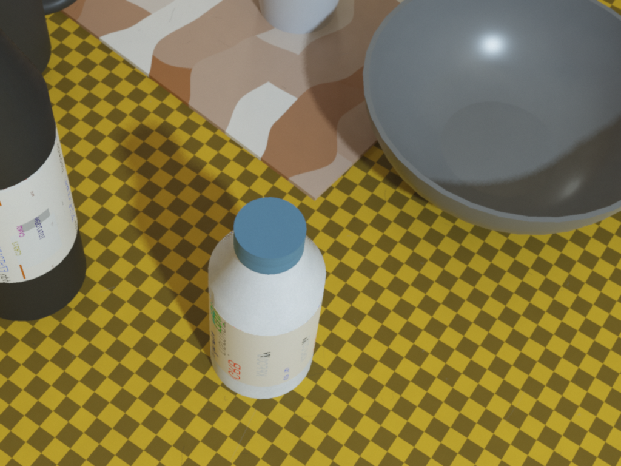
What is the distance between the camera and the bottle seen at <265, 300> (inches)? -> The bottle seen at <265, 300> sits about 17.1 inches away.
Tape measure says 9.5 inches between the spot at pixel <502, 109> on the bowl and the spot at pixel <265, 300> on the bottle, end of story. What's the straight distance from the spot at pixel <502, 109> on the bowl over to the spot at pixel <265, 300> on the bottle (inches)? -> No need to estimate: it's 9.5 inches.
